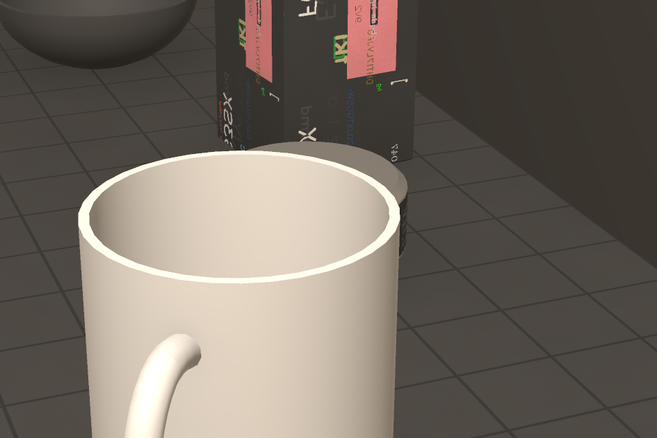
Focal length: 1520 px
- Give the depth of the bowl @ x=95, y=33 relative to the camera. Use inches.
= 32.7
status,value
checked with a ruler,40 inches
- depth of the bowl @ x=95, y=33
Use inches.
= 40
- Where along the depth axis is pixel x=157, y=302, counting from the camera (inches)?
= 19.1
